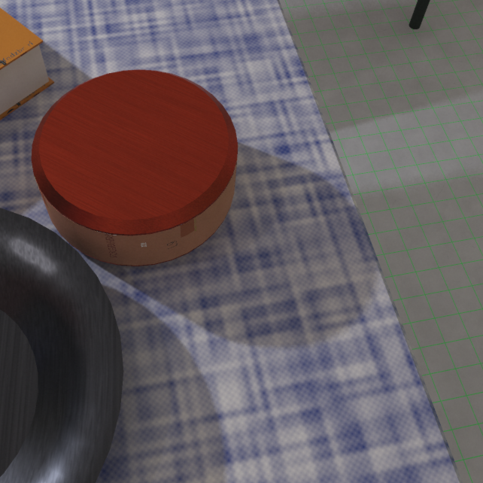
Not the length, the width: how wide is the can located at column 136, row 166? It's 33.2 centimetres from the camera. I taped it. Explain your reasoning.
Distance from the camera = 33.2 cm (as stated)
Endpoints: (31, 160), (235, 174)
Size in pixels = sqrt((235 - 31)**2 + (174 - 160)**2) = 204 px
Focal length ~ 640 px
True size = distance from the camera * size in pixels / focal length = 33.2 * 204 / 640 = 10.6 cm
